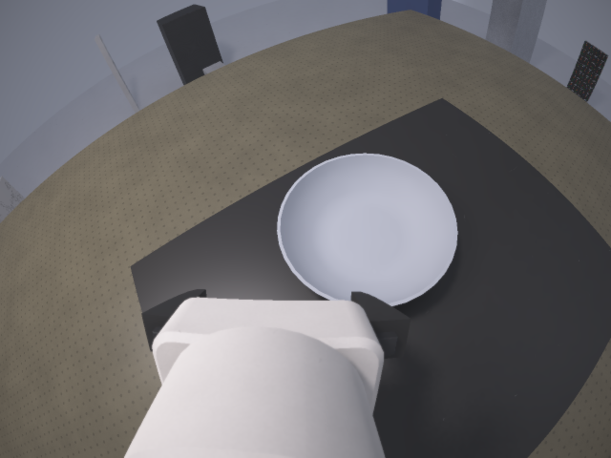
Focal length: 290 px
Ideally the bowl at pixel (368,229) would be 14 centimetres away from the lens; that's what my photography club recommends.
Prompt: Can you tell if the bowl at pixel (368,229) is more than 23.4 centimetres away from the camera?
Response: Yes

